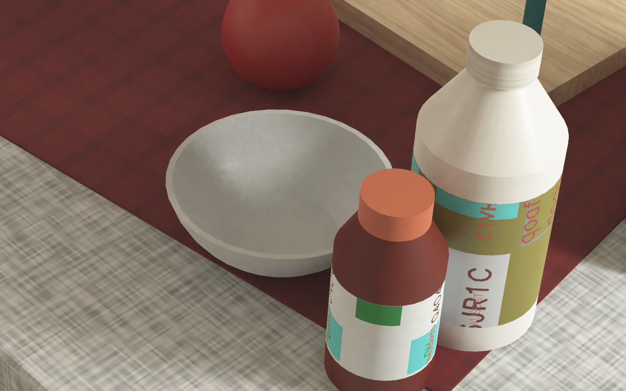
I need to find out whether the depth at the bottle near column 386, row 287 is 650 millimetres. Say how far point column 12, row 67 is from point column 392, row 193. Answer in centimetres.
29.5
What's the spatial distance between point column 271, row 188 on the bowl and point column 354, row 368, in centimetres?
13.6
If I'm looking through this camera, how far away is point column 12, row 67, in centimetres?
87.8
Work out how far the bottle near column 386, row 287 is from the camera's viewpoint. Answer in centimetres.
66.5
